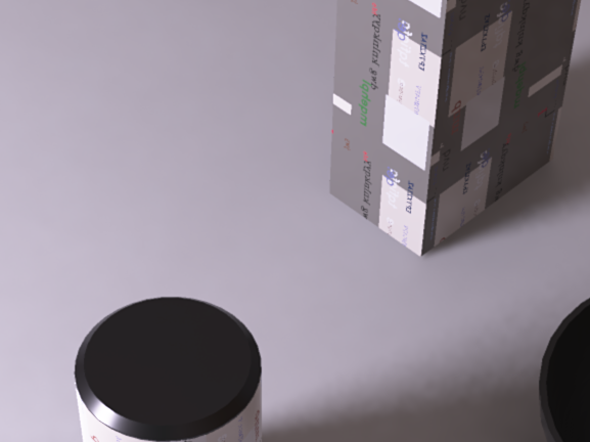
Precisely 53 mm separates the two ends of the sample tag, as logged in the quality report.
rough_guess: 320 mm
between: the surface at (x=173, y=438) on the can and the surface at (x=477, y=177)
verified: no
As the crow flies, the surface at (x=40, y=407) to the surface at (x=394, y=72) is 229 mm.
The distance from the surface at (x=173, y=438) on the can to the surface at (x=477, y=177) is 275 mm.
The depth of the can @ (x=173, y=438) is 603 mm.
